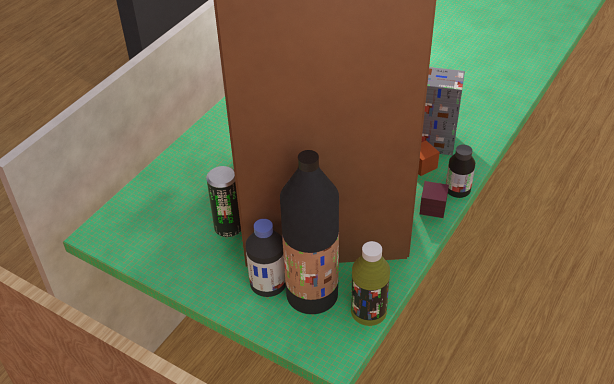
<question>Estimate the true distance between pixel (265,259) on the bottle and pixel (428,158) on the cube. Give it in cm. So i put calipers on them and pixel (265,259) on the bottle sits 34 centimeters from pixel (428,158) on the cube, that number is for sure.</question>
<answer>34 centimeters.</answer>
